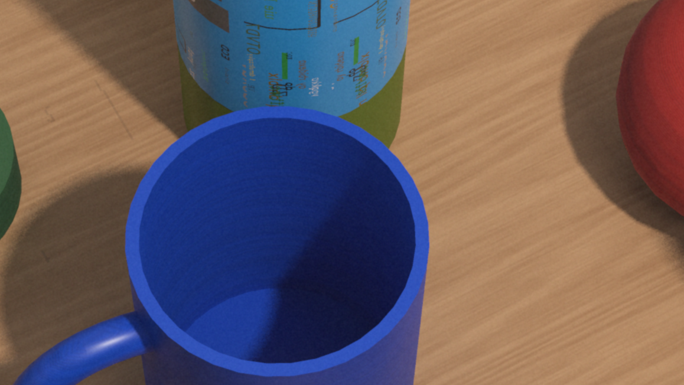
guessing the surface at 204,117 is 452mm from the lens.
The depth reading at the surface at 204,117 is 570mm.
